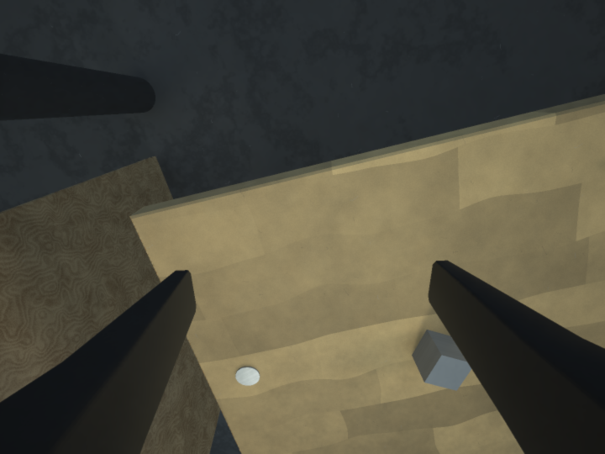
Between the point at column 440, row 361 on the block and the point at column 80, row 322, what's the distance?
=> Roughly 55.2cm.
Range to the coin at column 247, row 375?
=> The depth is 31.6cm.
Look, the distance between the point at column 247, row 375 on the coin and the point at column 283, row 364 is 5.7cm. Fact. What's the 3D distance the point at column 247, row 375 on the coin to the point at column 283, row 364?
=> 5.7cm, as you mentioned.
